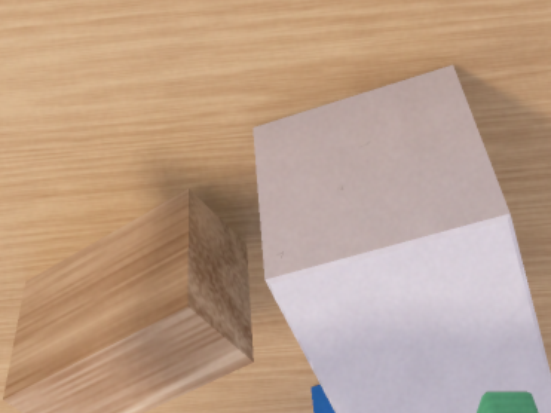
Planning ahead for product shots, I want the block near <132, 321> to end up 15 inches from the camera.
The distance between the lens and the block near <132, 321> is 7 inches.
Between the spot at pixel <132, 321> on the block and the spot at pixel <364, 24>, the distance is 3 inches.
